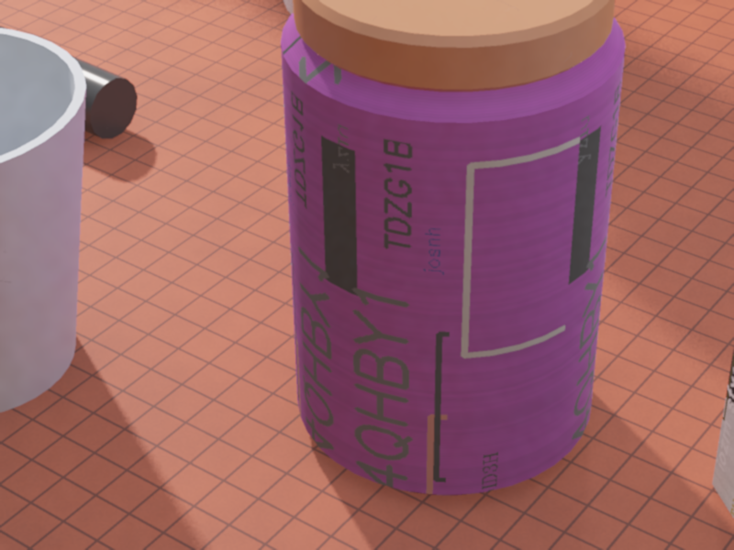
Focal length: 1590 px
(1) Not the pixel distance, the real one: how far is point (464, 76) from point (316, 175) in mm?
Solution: Around 52 mm.
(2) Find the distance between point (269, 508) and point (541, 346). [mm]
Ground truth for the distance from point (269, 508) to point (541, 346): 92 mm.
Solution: It's 92 mm, as stated.
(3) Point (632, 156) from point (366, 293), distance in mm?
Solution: 222 mm
